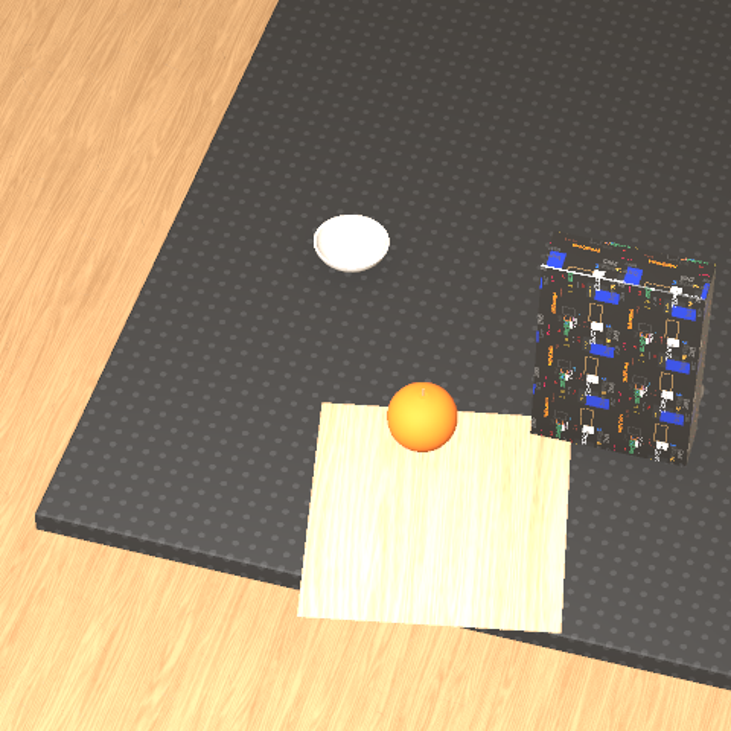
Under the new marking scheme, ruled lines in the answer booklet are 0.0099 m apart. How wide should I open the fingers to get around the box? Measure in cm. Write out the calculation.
Distance: about 380.5 cm
Edge pixels: (537, 332), (702, 365)
Size in the image = sqrt((702 - 537)^2 + (365 - 332)^2) = 168 px
Focal length: about 3470 px
Real size = distance * size in the image / focal length = 380.5 * 168 / 3470 = 18.4 cm
